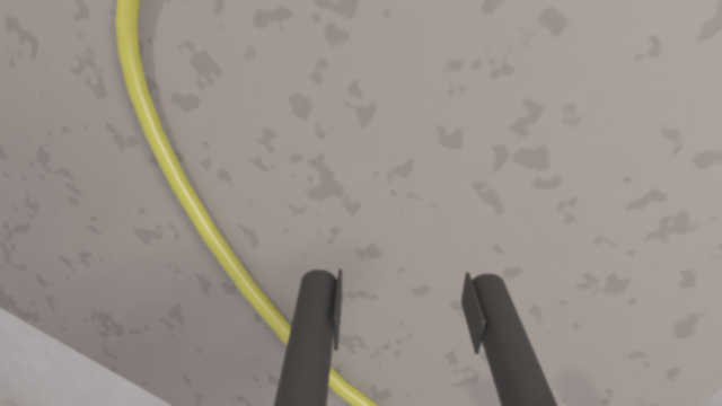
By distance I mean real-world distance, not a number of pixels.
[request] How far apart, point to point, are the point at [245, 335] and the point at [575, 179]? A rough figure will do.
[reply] 15 cm
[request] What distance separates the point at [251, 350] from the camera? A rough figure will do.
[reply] 19 cm
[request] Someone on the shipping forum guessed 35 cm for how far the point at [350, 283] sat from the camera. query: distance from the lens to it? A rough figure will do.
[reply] 17 cm
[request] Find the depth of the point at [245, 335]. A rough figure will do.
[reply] 19 cm
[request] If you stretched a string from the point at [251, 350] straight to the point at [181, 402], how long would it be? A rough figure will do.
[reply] 6 cm
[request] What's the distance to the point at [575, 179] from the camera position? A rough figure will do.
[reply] 14 cm
